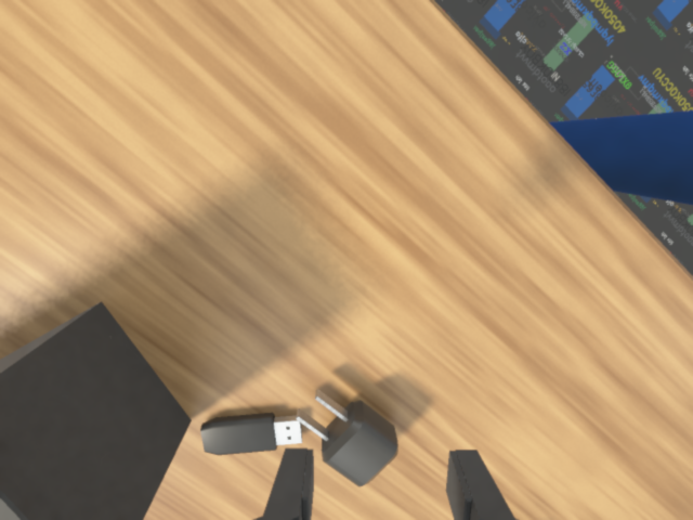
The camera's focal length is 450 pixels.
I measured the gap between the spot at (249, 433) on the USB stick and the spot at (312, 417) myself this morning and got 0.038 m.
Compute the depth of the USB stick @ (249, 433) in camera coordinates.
0.264 m.
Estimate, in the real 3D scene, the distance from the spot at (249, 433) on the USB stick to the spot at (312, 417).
0.038 m.
